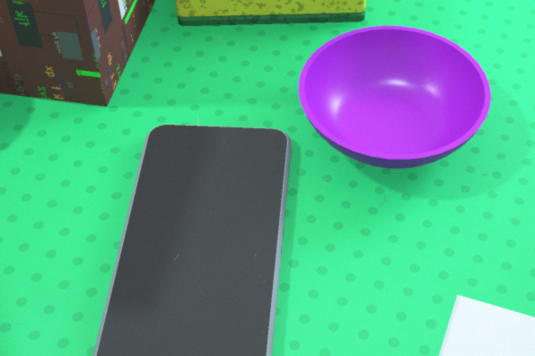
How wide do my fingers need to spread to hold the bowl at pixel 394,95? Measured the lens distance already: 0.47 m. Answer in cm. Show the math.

Distance: about 47.0 cm (from the question)
Edges: (299, 96), (490, 96)
Size in the image = 490 - 299 = 191 px
Focal length: about 940 px
Actual size = distance * size in the image / focal length = 47.0 * 191 / 940 = 9.6 cm
